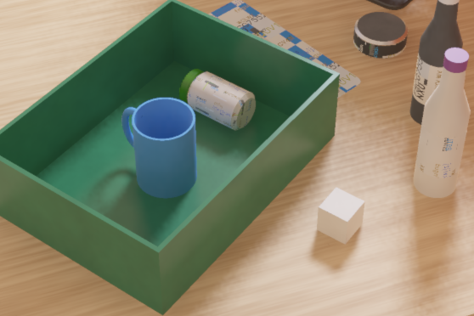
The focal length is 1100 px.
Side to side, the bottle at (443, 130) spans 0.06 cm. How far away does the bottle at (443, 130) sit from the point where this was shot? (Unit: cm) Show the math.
0.06 cm can't be right, so I'll go by the picture.
Physical size ≈ 5.8 cm
Edge pixels: (422, 119), (466, 126)
Size in the image = √((466 - 422)² + (126 - 119)²) = 45 px
Depth = focal length · physical size / size in the image = 1100 · 5.8 / 45 = 141.8 cm
